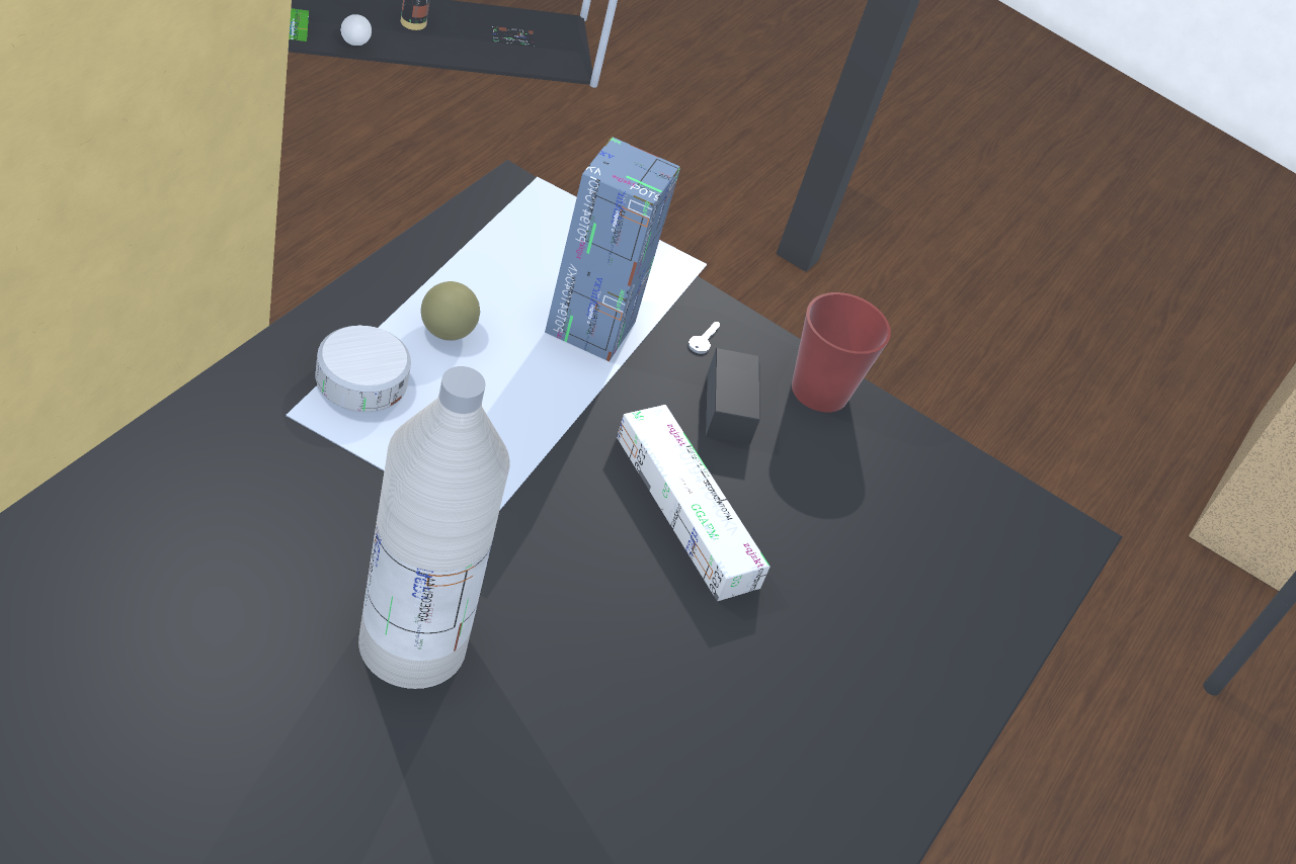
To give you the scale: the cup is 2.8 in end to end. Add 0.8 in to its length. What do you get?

3.6 in

